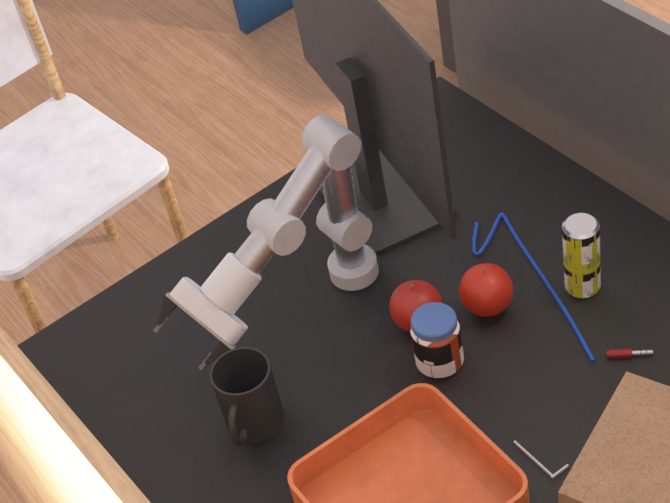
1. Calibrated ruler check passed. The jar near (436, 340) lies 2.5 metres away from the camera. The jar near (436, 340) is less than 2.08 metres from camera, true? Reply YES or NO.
NO
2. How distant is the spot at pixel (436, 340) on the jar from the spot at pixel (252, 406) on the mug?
0.37 metres
